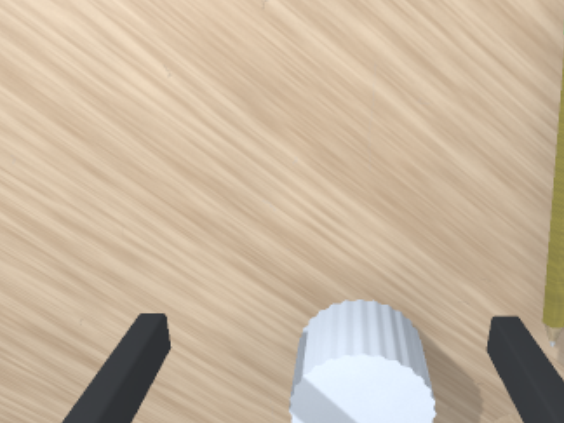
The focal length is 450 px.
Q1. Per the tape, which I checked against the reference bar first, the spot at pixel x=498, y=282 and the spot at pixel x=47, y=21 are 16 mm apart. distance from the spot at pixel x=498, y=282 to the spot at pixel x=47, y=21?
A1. It looks closer to 16.3 cm, so I'd double-check that 16 mm.

